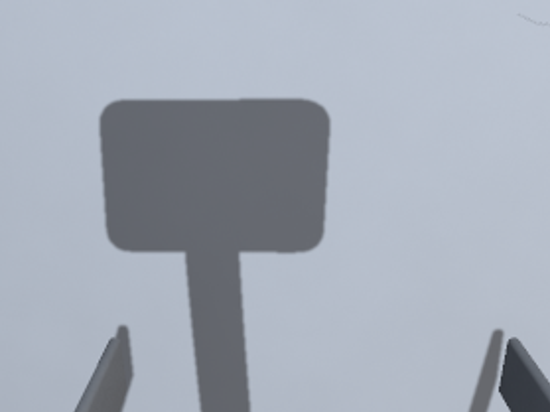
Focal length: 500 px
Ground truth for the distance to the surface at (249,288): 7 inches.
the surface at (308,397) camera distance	8 inches
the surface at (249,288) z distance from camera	7 inches
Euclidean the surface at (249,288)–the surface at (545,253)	4 inches
